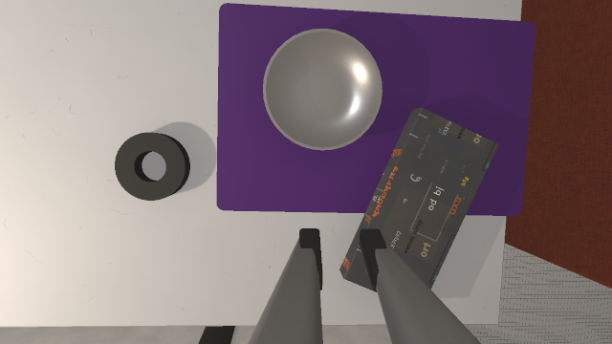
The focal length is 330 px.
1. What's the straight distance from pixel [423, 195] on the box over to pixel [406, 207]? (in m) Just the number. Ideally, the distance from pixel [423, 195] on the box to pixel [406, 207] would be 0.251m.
0.022
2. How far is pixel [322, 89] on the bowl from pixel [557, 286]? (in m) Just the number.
1.225
